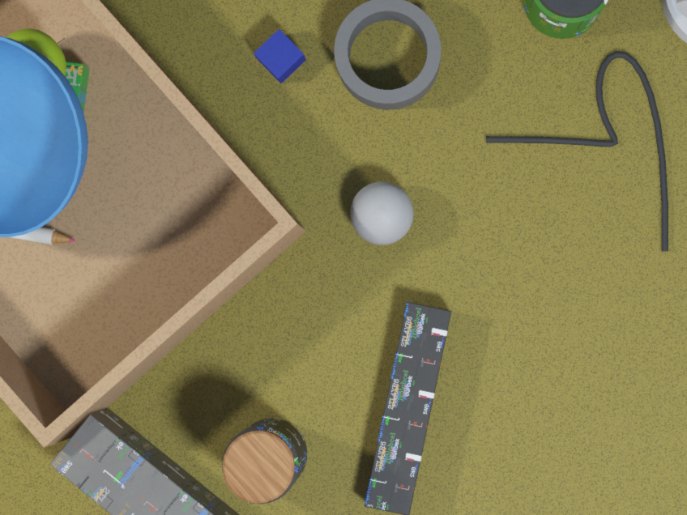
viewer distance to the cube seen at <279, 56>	1.52 m
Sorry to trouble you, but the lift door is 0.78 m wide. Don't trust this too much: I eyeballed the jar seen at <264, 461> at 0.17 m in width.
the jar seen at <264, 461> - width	0.07 m
